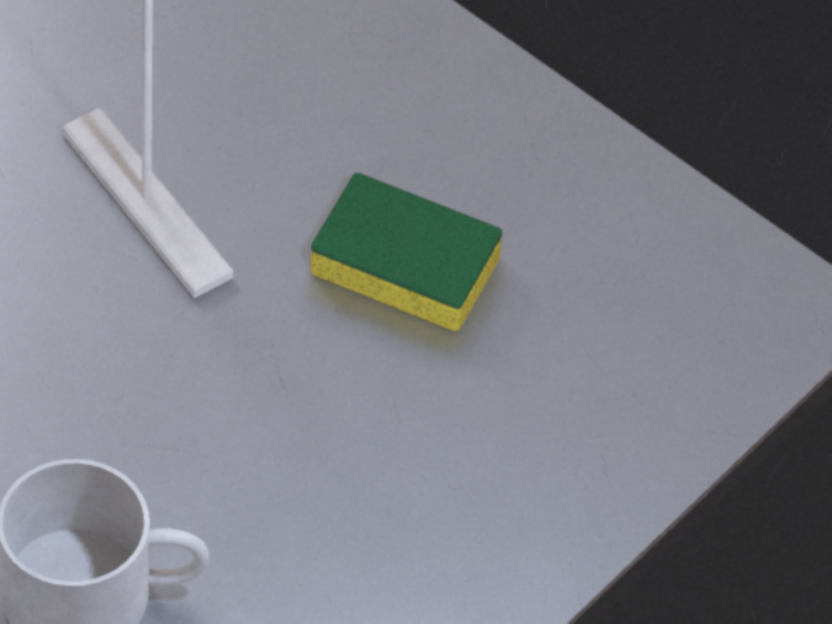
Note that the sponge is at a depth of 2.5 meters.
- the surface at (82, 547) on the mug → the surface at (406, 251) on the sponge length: 0.2 meters.
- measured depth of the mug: 2.4 meters.
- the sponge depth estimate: 2.5 meters.
